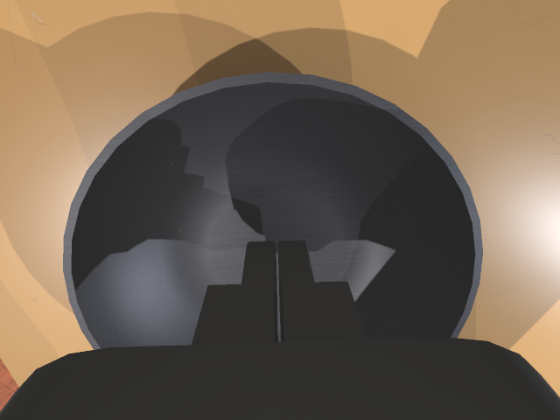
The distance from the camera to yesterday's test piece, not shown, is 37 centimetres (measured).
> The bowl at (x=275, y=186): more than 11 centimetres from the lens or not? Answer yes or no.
yes
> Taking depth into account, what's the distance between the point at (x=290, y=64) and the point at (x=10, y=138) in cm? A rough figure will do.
approx. 12 centimetres
